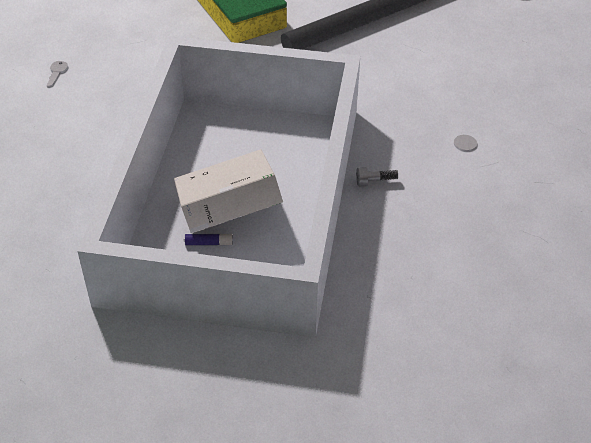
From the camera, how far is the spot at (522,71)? 105.6 cm
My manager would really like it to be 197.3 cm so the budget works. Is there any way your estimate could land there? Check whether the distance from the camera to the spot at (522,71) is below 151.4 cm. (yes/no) yes
